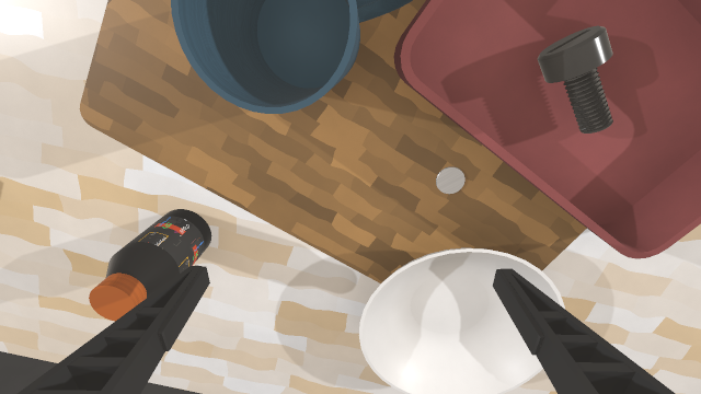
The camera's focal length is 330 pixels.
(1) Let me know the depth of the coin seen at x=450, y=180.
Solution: 0.272 metres
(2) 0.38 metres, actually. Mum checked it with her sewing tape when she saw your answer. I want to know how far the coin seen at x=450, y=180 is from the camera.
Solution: 0.38 metres
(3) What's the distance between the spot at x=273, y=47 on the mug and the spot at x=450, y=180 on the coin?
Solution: 0.241 metres
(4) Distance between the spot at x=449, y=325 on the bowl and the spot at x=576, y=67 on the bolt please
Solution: 0.35 metres
